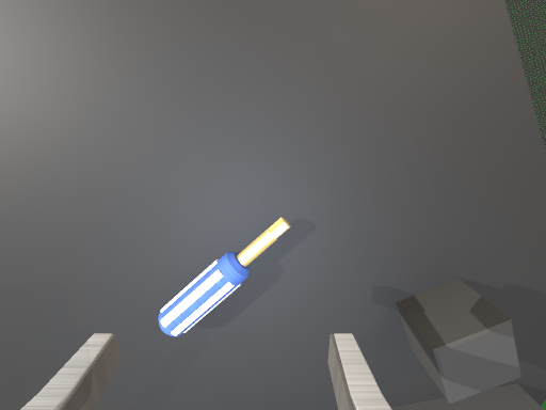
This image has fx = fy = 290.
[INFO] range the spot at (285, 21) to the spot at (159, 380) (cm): 23
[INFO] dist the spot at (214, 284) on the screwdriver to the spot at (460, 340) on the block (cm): 13
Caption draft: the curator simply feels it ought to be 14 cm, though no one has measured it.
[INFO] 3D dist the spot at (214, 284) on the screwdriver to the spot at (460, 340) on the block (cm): 13
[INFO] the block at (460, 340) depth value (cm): 15
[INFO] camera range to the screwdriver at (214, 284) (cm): 15
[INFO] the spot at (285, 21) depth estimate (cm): 14
